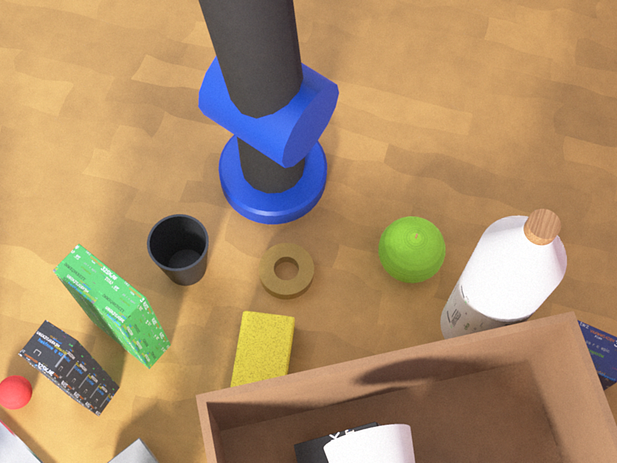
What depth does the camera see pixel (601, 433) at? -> Its depth is about 83 cm.
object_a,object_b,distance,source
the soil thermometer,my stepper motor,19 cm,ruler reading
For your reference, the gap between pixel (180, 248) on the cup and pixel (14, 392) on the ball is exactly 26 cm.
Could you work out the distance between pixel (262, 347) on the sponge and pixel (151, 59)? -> 46 cm
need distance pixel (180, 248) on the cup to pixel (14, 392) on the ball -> It comes to 26 cm.
